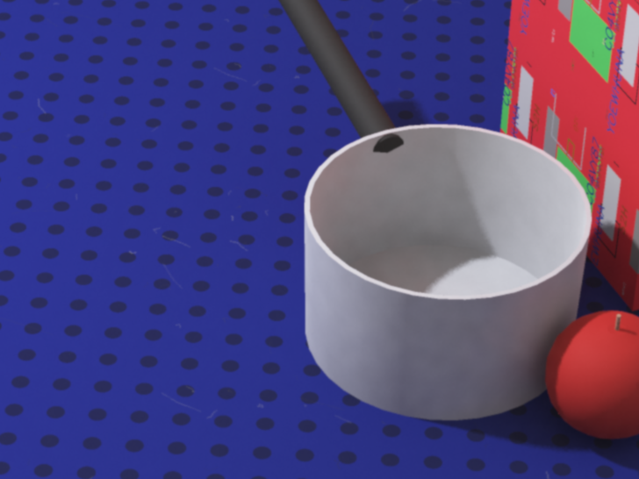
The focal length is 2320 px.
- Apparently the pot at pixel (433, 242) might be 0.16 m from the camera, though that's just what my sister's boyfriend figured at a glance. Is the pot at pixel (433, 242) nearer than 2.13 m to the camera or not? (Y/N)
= Y
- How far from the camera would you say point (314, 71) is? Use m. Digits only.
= 1.66
